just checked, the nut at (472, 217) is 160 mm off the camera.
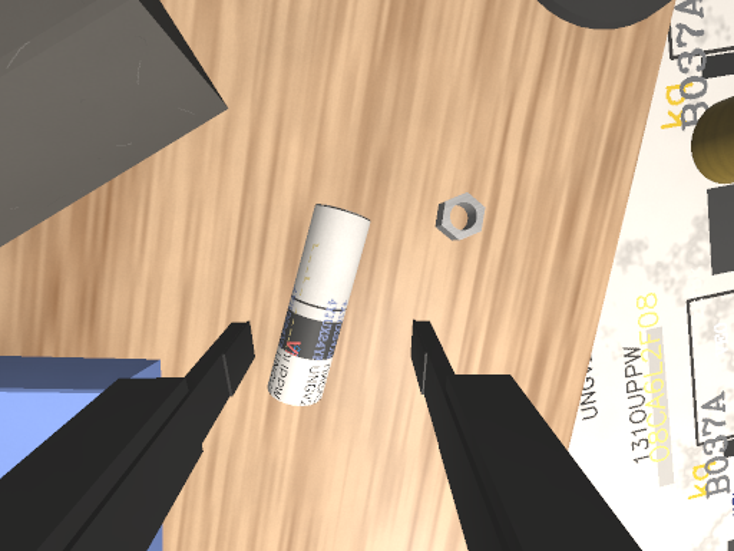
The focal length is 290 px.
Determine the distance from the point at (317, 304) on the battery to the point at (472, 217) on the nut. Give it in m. about 0.097 m
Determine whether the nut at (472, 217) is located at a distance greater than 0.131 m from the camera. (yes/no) yes
